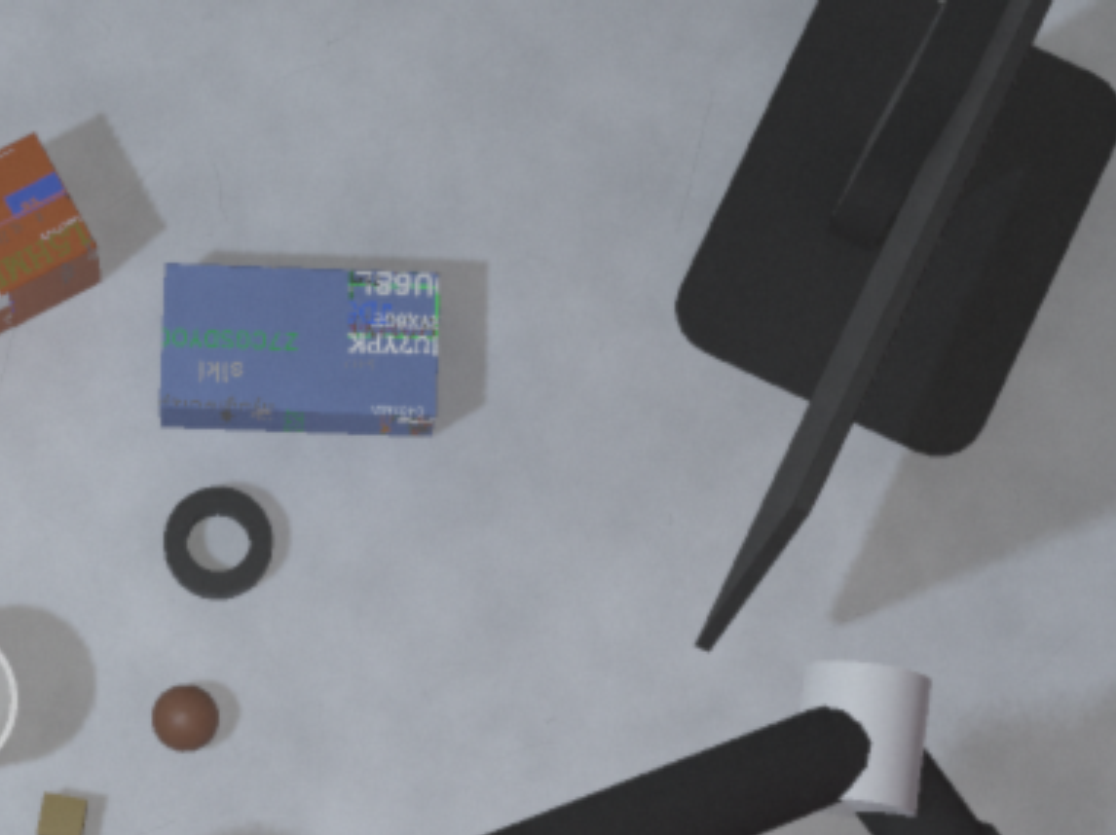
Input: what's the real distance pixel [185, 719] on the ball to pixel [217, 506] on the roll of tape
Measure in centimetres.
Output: 11 centimeters
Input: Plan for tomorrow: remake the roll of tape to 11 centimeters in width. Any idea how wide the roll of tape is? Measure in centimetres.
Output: 5 centimeters
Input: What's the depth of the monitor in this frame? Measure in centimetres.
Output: 209 centimeters
